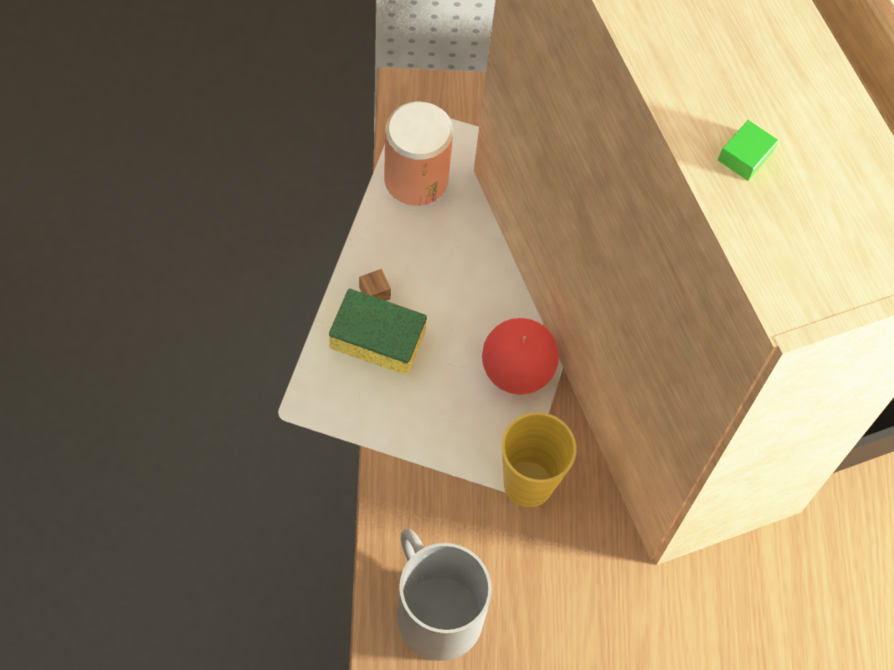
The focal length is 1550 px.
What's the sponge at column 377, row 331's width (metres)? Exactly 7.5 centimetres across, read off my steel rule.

0.075

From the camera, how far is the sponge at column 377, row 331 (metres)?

1.857

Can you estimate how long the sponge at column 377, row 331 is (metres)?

0.106

